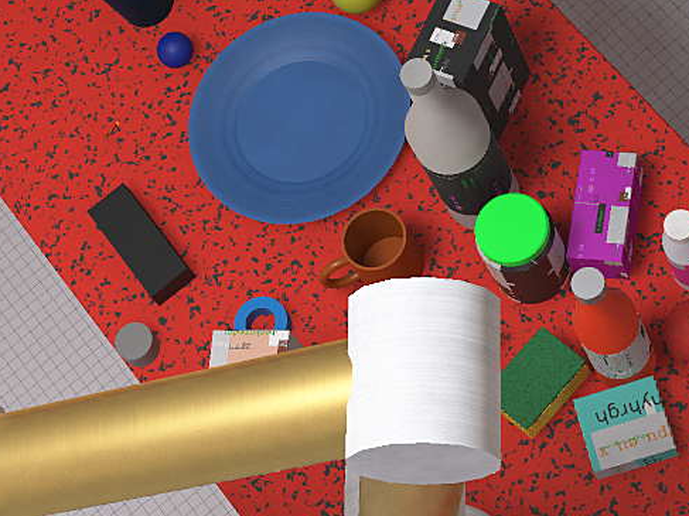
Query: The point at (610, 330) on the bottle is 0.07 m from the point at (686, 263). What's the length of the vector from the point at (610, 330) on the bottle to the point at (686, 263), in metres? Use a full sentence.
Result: Taking depth into account, the point at (610, 330) on the bottle and the point at (686, 263) are 0.07 m apart.
